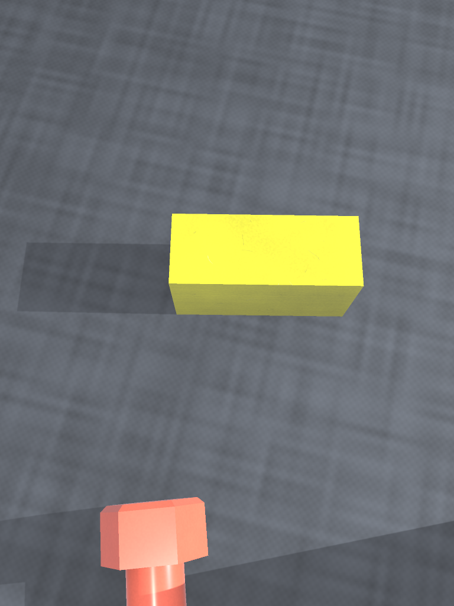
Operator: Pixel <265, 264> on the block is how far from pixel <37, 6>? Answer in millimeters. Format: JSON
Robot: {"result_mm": 197}
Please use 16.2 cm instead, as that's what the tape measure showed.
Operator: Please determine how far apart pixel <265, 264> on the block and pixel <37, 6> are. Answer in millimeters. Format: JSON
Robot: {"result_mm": 162}
